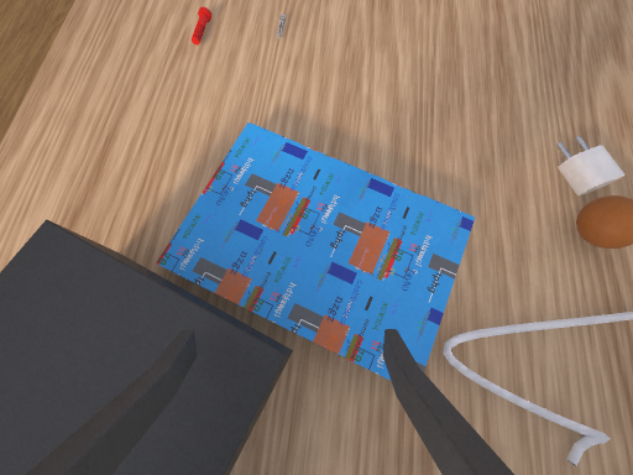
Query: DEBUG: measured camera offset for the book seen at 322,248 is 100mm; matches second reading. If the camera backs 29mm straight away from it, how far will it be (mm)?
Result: 129mm
